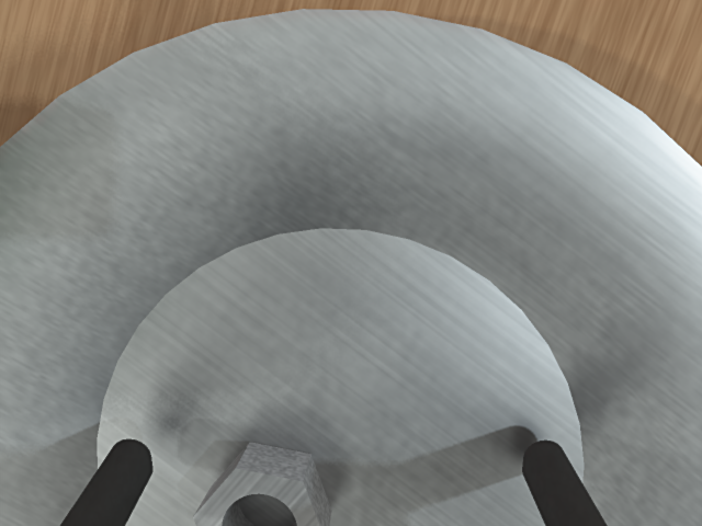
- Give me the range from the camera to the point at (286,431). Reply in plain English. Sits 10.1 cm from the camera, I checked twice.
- The range from the camera to the point at (286,431) is 10.1 cm.
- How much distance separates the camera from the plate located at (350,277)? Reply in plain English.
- Along the camera's viewing axis, the plate located at (350,277) is 9.8 cm out.
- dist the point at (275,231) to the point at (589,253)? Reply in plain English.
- Taking depth into account, the point at (275,231) and the point at (589,253) are 5.3 cm apart.
